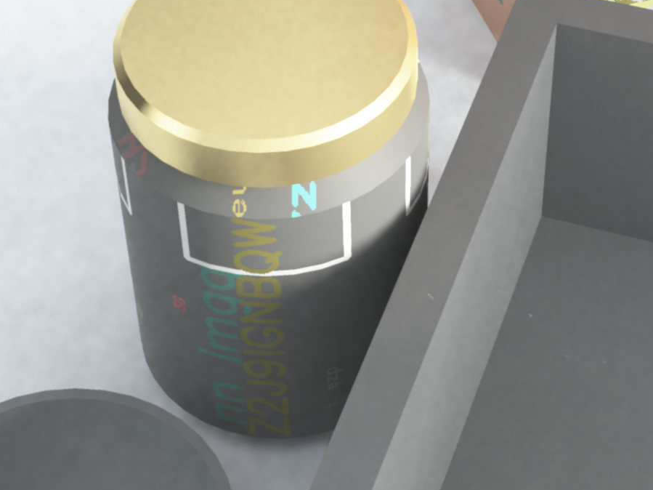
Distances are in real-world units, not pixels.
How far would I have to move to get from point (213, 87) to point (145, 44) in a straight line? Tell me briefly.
Straight line: 0.021 m.
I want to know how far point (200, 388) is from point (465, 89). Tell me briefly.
Roughly 0.146 m.
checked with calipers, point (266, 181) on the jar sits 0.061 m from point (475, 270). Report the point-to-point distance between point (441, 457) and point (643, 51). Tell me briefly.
0.113 m
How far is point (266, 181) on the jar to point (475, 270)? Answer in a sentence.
The answer is 0.061 m.
